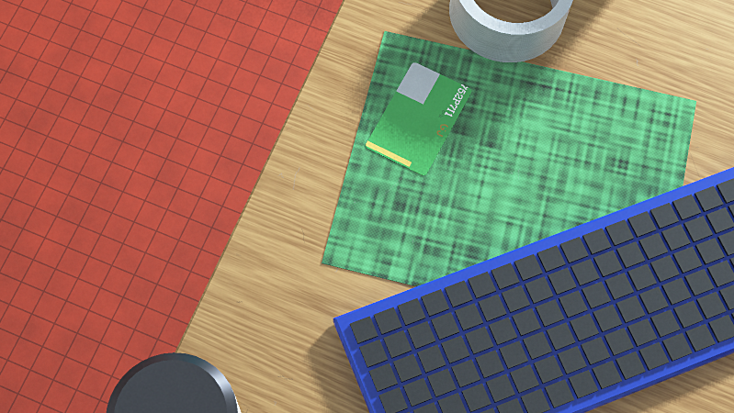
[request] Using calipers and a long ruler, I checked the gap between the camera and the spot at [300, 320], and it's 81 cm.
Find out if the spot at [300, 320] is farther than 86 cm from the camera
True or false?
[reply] false
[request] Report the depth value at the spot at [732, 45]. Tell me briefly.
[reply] The depth is 89 cm.
